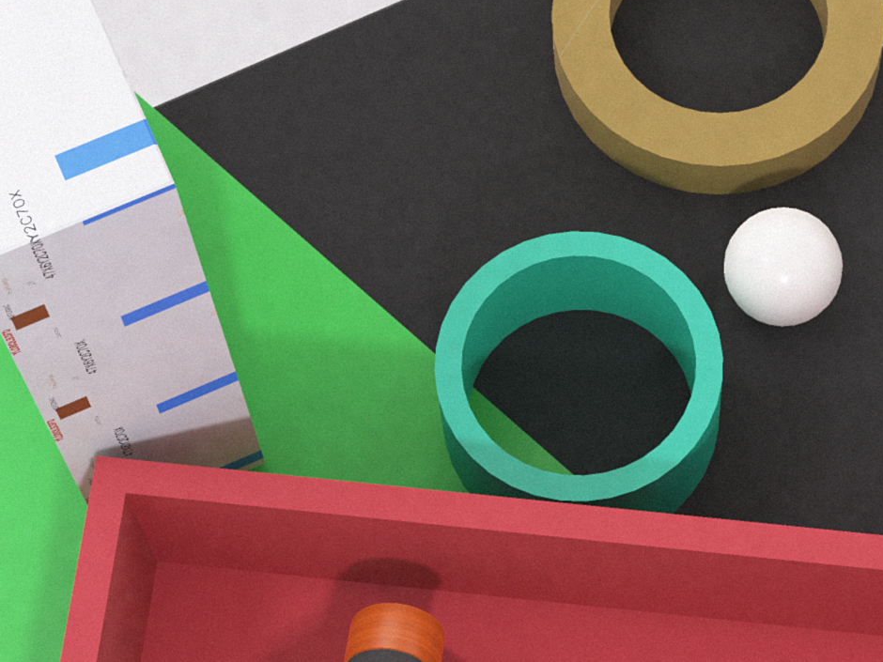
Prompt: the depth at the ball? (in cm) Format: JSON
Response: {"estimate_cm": 104.8}

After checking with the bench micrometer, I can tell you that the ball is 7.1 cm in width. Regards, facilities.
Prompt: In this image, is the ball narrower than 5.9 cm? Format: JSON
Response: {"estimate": false}

